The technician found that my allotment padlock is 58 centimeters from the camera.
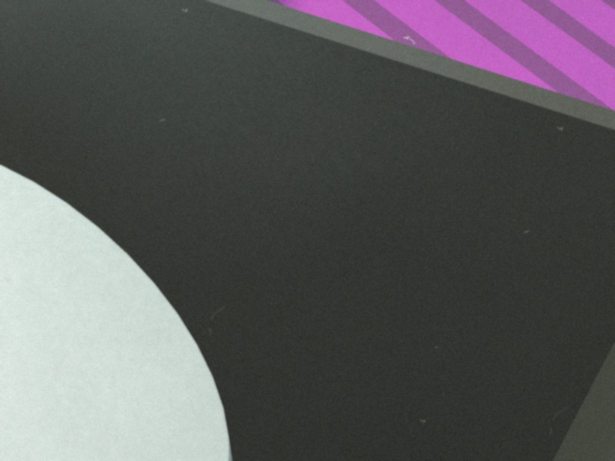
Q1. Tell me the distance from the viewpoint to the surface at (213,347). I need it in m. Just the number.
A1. 0.423

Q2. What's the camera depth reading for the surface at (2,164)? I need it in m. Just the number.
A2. 0.4

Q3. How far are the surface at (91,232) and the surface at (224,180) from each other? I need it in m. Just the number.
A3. 0.059

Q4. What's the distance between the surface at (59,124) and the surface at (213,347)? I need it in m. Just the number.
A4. 0.059

